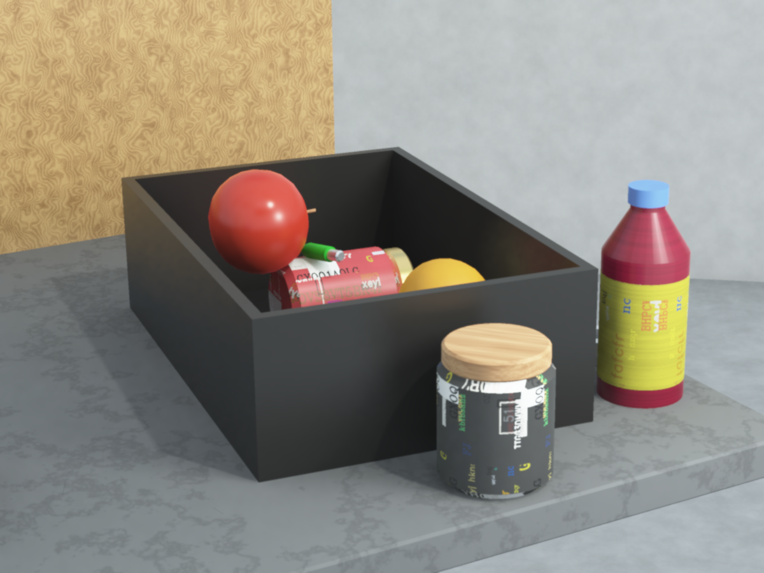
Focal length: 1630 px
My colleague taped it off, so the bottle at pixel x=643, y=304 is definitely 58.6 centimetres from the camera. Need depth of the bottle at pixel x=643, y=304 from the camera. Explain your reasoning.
Depth: about 58.6 cm (from the question)
So the depth is 58.6 cm.
